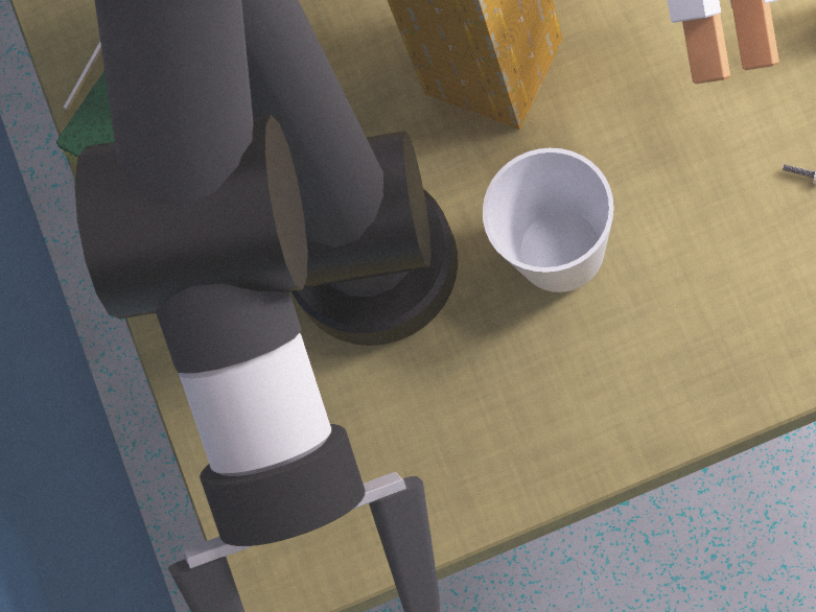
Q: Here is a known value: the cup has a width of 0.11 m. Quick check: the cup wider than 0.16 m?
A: No.
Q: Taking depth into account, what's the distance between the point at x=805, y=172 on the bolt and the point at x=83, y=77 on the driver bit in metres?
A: 0.64 m.
